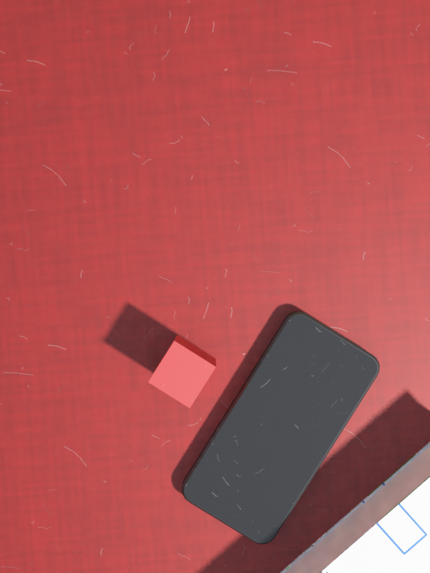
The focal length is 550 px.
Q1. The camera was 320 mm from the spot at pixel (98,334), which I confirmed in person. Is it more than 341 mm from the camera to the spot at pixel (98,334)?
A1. No.

